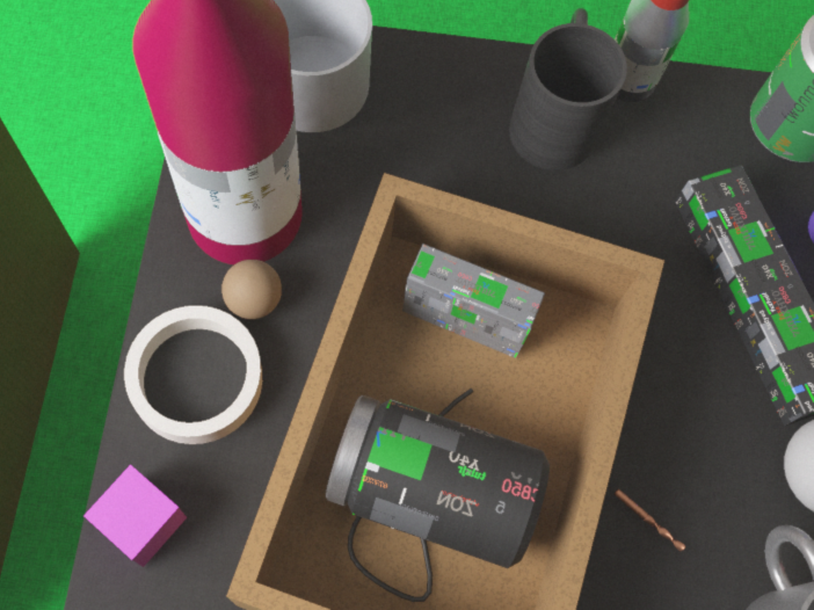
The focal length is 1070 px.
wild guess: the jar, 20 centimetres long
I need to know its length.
12.9 centimetres.
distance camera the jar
66.2 centimetres.
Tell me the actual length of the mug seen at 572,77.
11.6 centimetres.
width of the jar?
7.6 centimetres.
